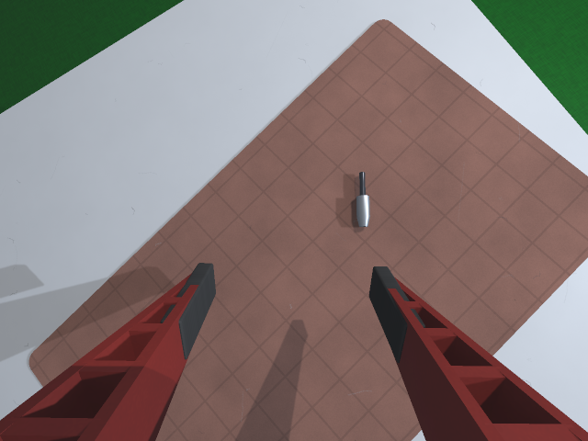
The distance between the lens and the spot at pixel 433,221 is 0.188 m.
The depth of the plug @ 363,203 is 0.184 m.
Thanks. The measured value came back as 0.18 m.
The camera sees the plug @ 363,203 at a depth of 0.18 m.
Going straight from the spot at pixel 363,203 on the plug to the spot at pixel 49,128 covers 0.261 m.
